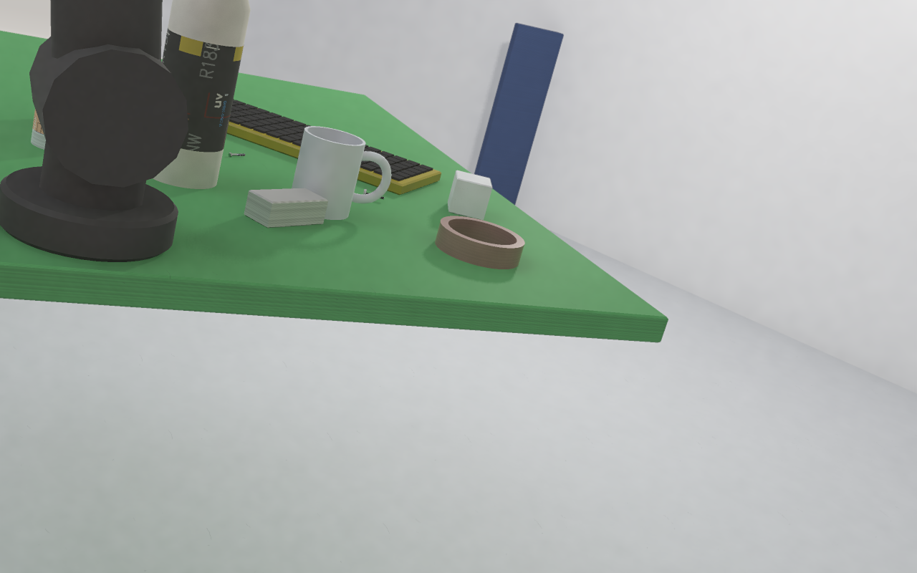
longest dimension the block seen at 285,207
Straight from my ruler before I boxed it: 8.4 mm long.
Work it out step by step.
8.4 mm can't be right, so I'll go by the picture.
Depth ≈ 109.1 cm
Opposite edges: (245, 209), (326, 206)
Apparent size = √((326 − 245)² + (209 − 206)²) = 81 px
Focal length ≈ 1090 px
Real size = depth × apparent size ÷ focal length = 109.1 × 81 ÷ 1090 = 8.1 cm
